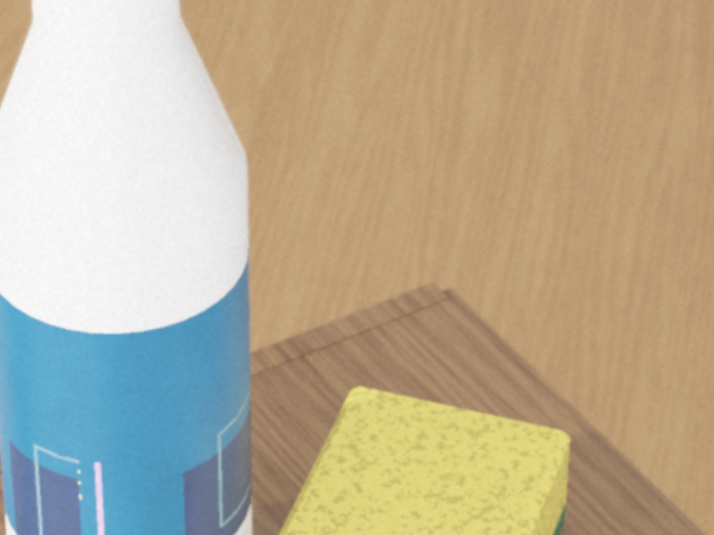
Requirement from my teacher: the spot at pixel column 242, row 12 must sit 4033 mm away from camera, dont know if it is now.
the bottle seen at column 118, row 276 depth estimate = 700 mm
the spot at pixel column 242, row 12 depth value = 3498 mm
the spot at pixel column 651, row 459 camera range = 2935 mm
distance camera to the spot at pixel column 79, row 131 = 687 mm
